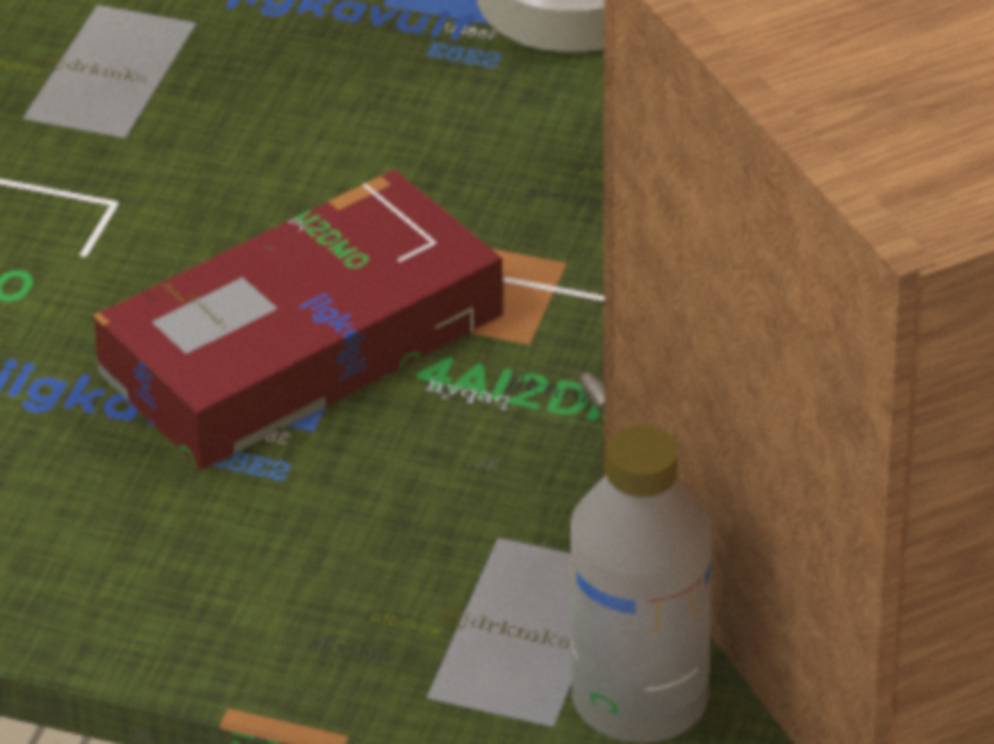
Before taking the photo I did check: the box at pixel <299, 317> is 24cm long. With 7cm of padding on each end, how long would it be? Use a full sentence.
It works out to 38cm.
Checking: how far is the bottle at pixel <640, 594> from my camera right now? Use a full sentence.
The camera is separated from the bottle at pixel <640, 594> by 215cm.
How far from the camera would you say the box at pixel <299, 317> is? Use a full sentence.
The distance between the lens and the box at pixel <299, 317> is 245cm.
